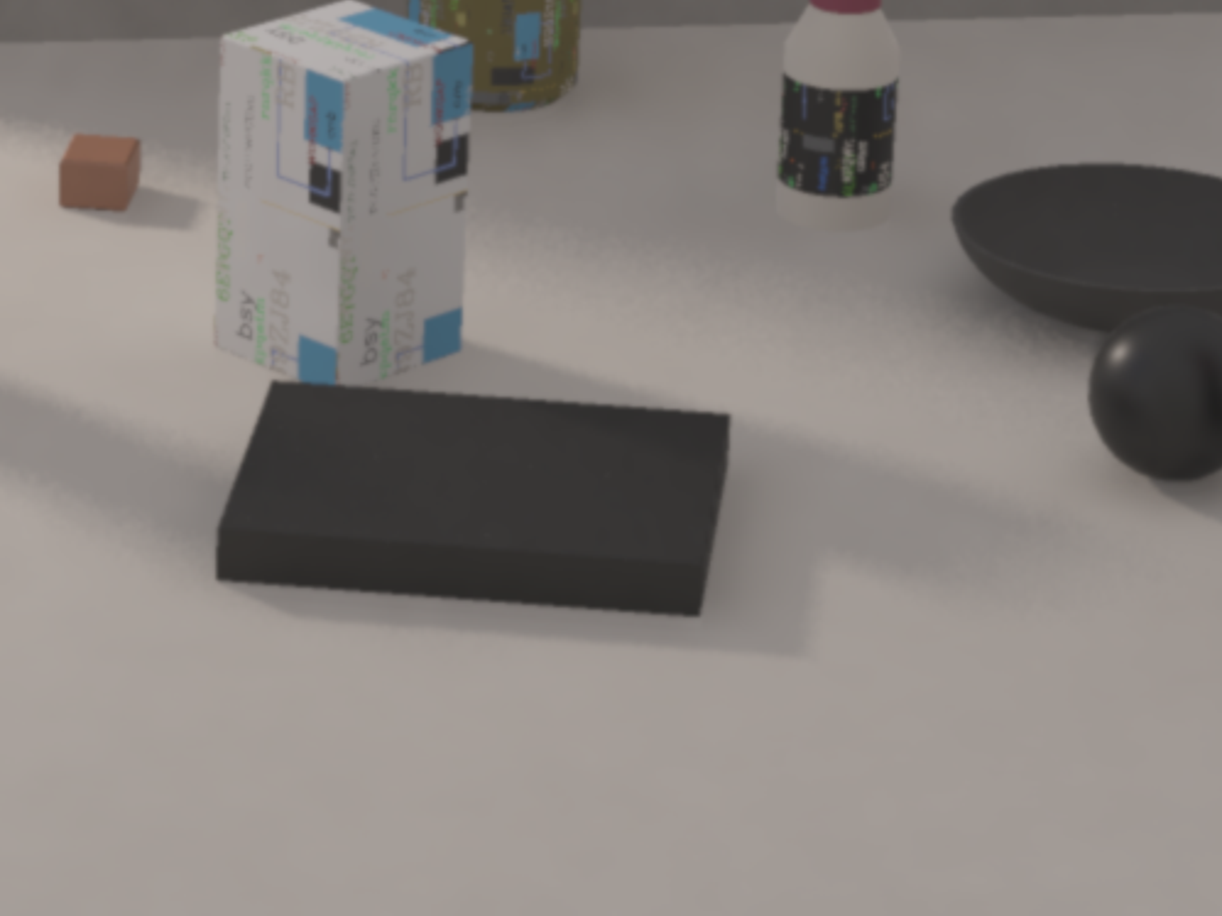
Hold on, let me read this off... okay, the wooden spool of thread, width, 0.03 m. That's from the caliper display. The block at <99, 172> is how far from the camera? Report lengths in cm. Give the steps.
Real size ≈ 3.2 cm
Edges: (59, 173), (138, 173)
Size in pixels = 138 - 59 = 79 px
Focal length ≈ 6390 px
Depth = focal length · real size / size in pixels = 6390 · 3.2 / 79 = 258.8 cm
